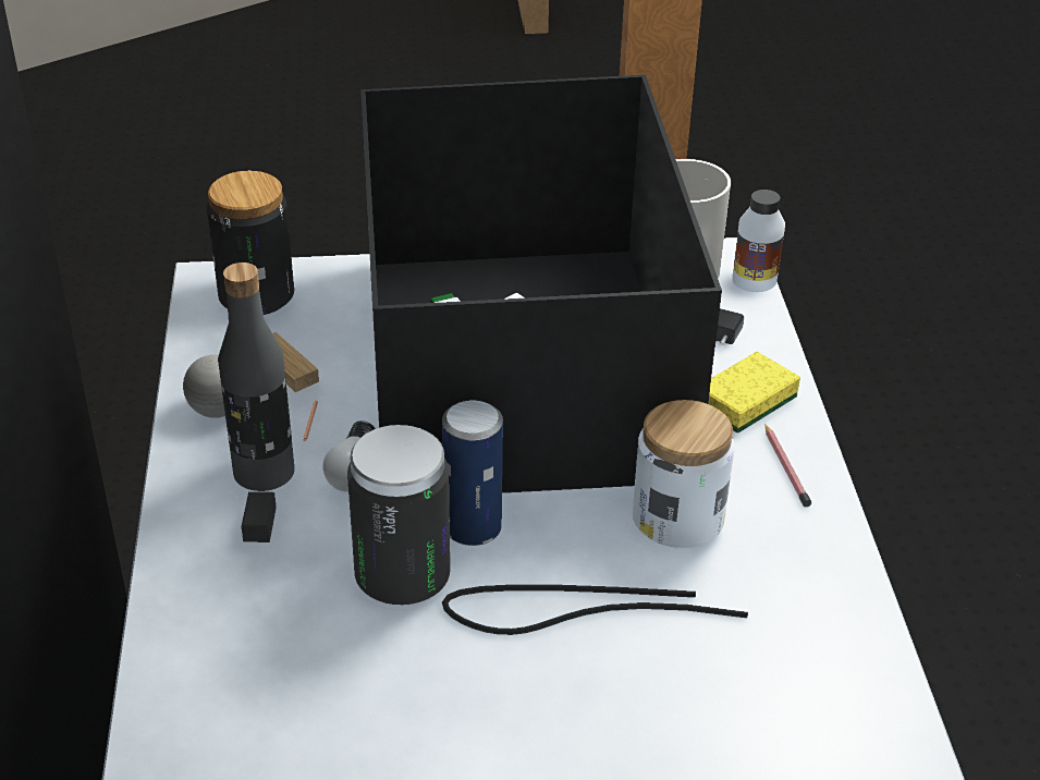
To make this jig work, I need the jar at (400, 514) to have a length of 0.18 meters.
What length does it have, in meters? 0.16 meters
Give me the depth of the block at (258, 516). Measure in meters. 1.44 meters
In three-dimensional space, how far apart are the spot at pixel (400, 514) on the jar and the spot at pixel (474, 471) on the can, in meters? 0.1 meters
